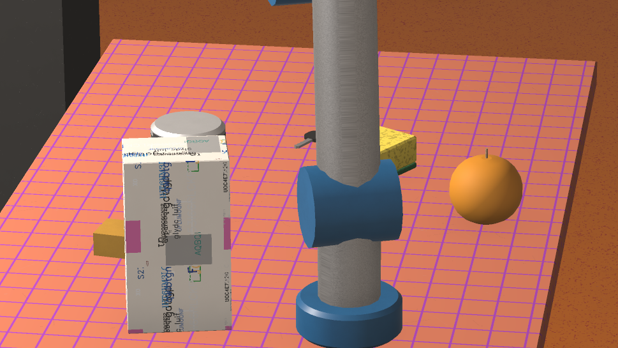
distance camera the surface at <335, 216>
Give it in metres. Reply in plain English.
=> Estimated at 2.82 meters.
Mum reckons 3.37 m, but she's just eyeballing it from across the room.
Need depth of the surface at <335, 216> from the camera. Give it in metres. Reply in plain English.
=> It's about 2.82 meters away.
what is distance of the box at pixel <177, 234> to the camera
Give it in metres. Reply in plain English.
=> Somewhere near 2.86 meters.
